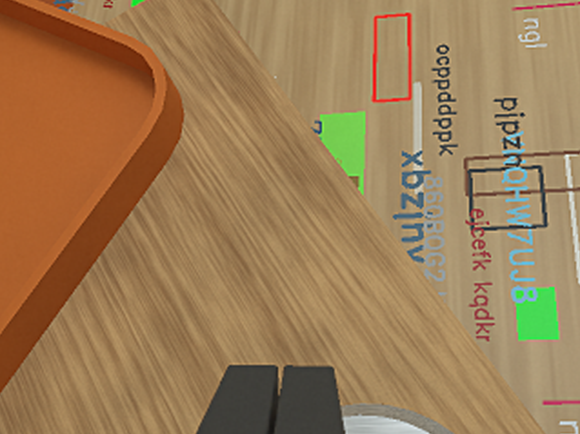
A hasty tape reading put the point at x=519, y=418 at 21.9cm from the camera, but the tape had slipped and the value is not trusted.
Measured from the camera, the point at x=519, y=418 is 30.1cm away.
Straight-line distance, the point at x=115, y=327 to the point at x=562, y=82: 22.7cm.
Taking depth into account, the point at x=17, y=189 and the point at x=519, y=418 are 25.3cm apart.
